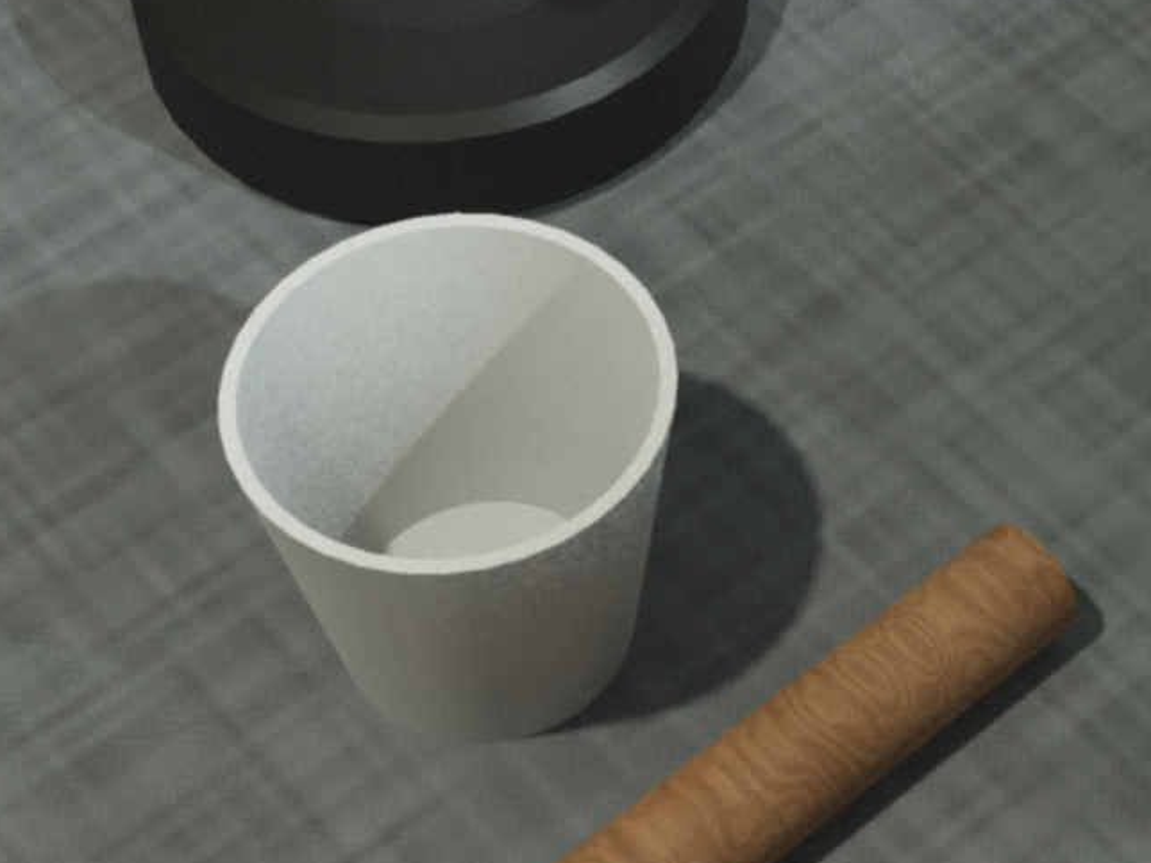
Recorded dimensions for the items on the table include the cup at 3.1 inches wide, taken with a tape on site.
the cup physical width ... 3.1 inches
